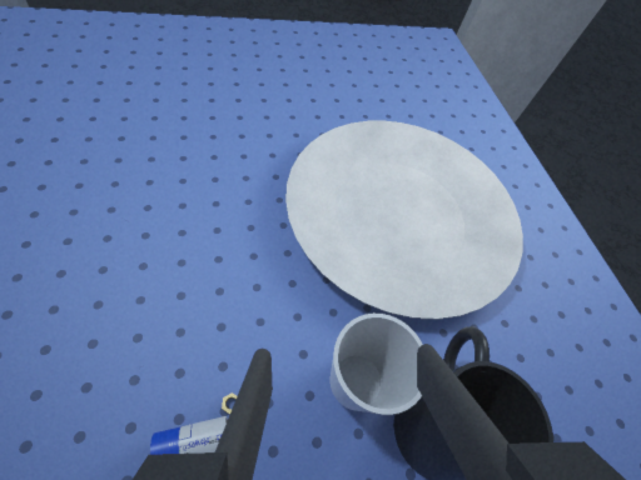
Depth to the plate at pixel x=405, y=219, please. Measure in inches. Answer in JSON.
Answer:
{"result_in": 15.6}
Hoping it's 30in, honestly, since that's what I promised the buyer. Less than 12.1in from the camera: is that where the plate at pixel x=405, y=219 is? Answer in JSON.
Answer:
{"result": false}
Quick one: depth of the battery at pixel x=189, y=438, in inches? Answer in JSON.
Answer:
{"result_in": 9.6}
